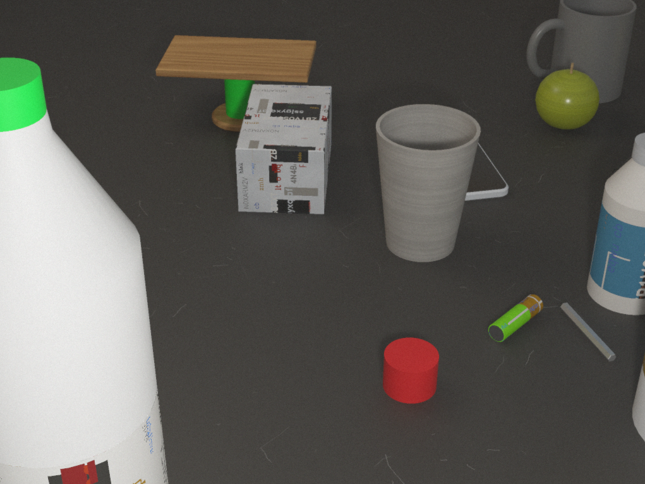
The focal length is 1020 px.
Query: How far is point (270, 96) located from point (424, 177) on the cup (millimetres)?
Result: 222 mm
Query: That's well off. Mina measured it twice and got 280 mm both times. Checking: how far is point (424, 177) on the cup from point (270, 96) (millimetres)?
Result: 280 mm
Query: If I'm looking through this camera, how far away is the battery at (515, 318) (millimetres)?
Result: 930 mm
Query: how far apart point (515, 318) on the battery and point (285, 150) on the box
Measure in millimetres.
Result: 303 mm
